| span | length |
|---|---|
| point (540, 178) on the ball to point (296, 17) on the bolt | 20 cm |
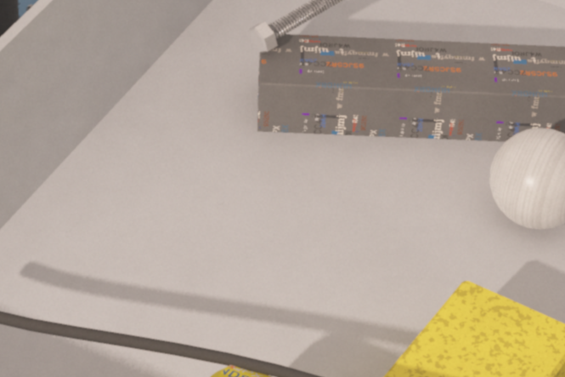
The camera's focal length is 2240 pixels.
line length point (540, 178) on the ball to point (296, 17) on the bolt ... 20 cm.
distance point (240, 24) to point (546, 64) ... 21.5 cm.
